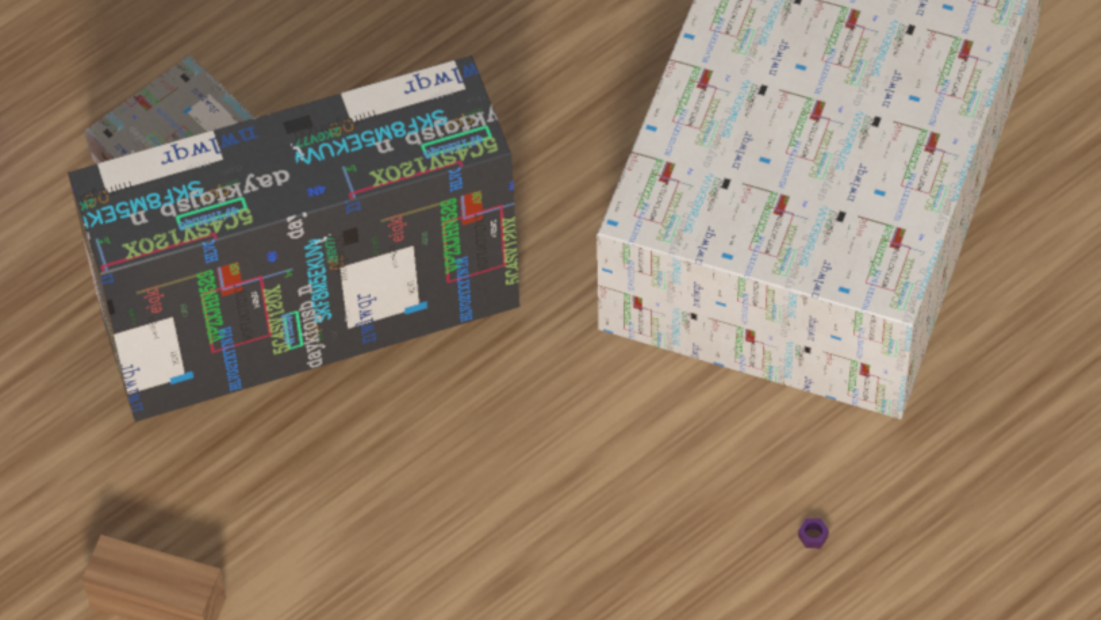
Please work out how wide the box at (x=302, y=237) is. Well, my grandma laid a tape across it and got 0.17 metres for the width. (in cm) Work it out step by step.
Actual size = 17.0 cm (as stated)
Answer: 17.0 cm
